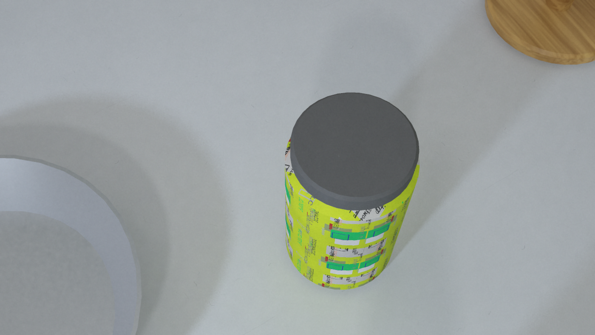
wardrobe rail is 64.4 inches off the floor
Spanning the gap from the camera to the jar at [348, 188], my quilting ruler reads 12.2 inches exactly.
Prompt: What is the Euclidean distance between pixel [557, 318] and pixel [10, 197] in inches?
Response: 14

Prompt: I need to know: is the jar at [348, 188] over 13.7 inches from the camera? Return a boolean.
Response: false

